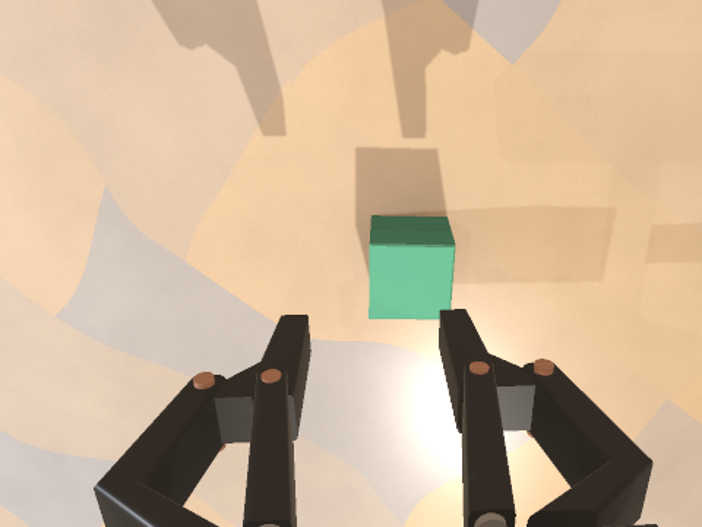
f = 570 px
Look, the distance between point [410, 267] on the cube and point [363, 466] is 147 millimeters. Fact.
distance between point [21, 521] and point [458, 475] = 260 millimeters
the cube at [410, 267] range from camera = 232 millimeters
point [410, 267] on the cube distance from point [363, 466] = 147 millimeters
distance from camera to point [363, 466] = 323 millimeters
